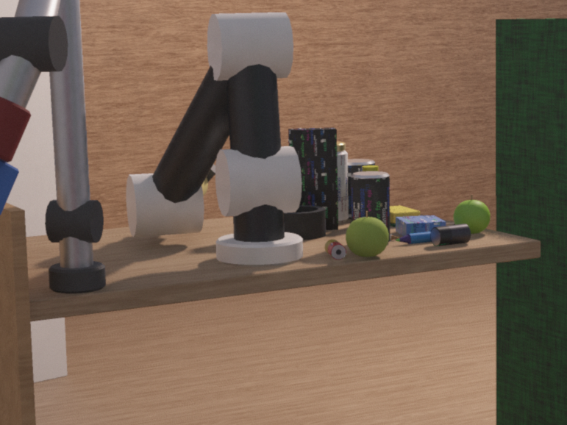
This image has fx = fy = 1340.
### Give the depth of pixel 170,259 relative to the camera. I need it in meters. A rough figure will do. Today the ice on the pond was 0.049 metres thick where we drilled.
2.2 metres

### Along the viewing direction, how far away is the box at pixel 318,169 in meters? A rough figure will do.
2.4 metres

